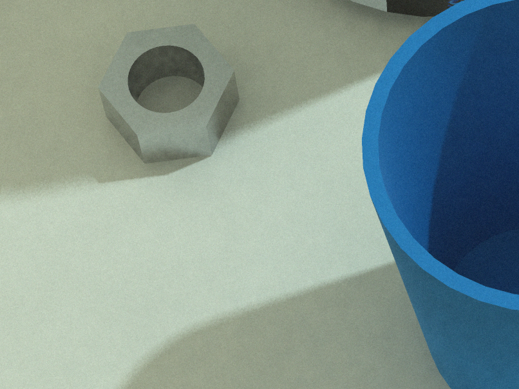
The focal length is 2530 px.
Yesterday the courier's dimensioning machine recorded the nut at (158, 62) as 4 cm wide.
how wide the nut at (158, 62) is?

4 cm

